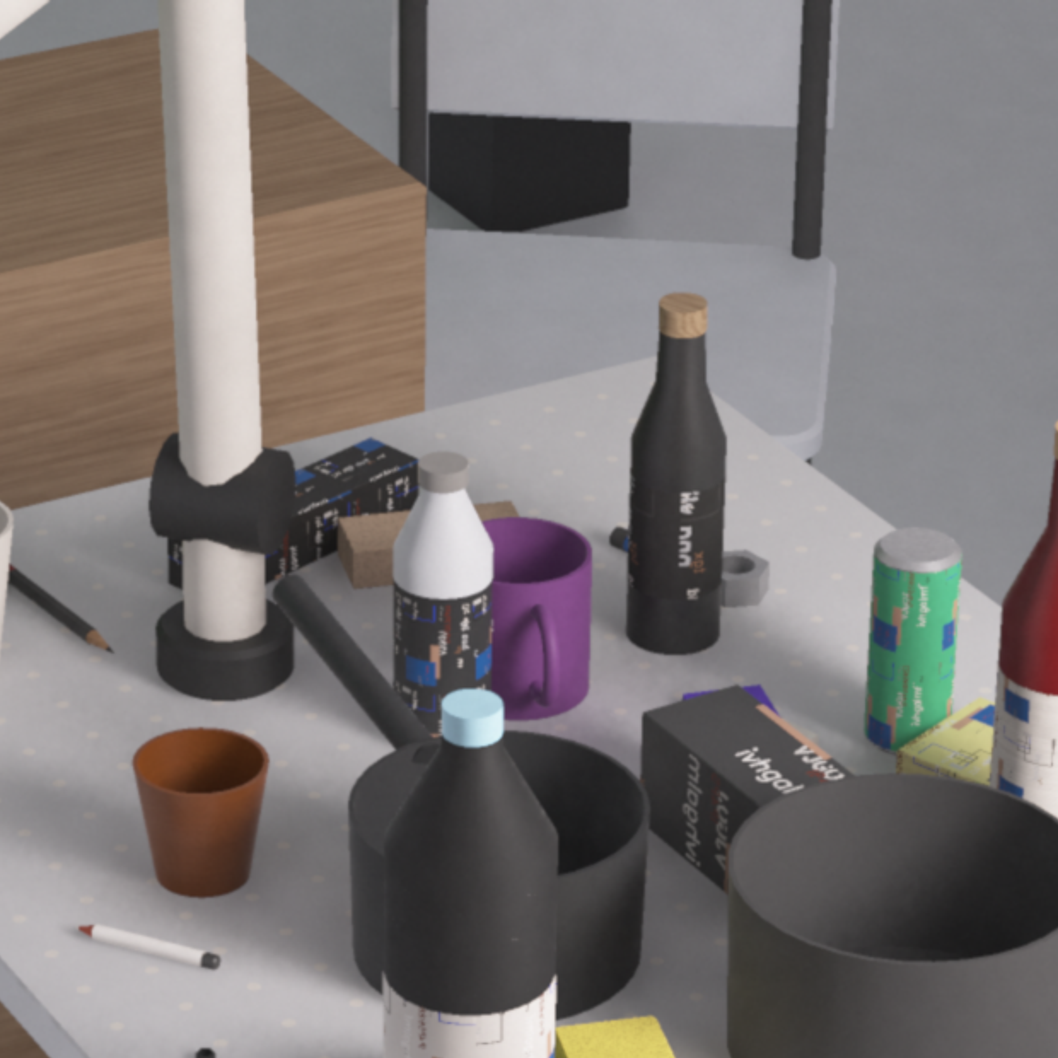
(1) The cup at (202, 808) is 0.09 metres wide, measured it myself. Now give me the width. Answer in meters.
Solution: 0.09 metres wide.
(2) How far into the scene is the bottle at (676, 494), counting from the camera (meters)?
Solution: The depth is 4.23 metres.
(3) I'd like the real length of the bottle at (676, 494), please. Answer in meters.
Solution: 0.32 metres end to end.
